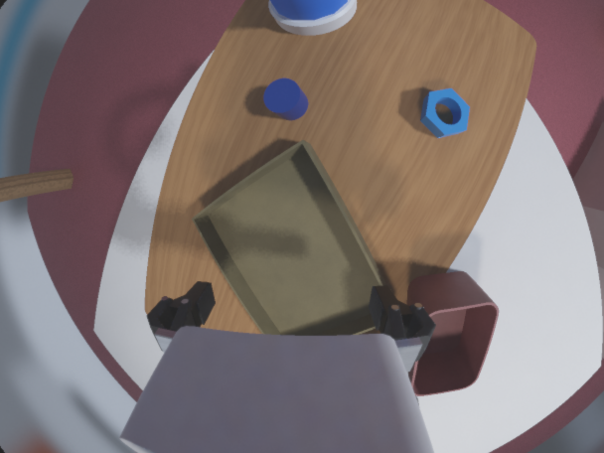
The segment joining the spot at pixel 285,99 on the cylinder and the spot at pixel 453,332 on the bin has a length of 289mm.
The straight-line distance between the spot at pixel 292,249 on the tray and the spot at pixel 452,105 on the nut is 204mm.
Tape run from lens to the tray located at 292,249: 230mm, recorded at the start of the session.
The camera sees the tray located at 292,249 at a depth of 230mm.
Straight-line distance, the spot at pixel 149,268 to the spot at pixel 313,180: 278mm.
